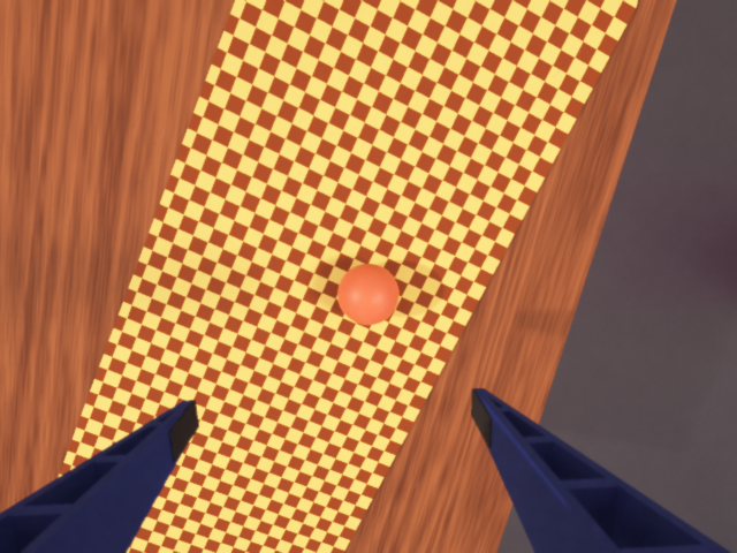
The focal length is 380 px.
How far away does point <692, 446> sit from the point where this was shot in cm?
roughly 134.5cm
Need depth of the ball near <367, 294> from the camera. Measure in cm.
roughly 24.6cm
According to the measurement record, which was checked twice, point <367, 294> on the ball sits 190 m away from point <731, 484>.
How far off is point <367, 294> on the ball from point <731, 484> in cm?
That 190 m doesn't fit this picture. I'd estimate 188.6cm.
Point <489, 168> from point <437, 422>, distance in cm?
roughly 20.4cm
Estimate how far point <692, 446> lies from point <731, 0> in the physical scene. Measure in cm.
roughly 140.1cm
